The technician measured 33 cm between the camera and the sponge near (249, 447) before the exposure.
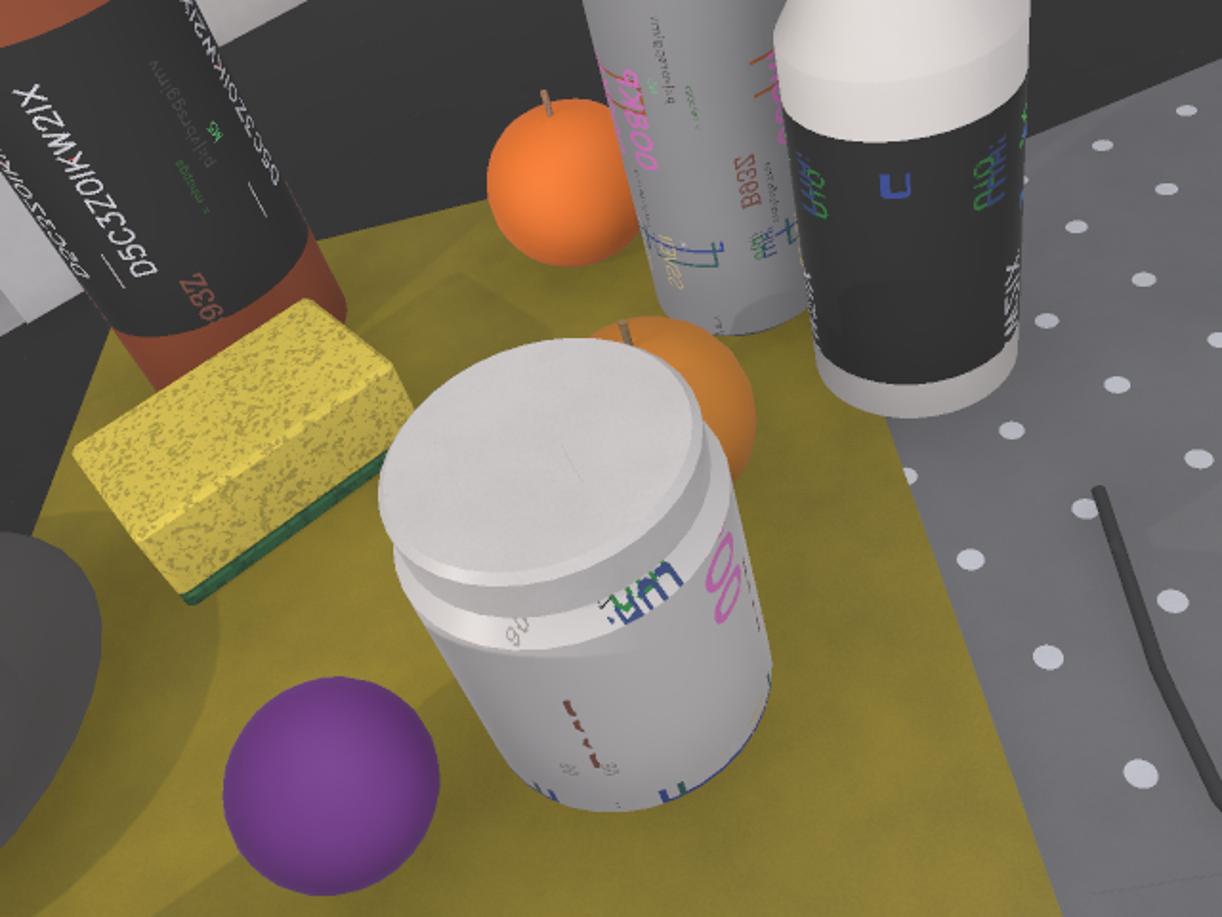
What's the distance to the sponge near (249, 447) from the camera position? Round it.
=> The sponge near (249, 447) sits 33 cm from the camera.
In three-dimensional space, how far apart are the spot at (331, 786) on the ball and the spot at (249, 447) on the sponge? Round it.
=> Straight-line distance, the spot at (331, 786) on the ball to the spot at (249, 447) on the sponge: 13 cm.
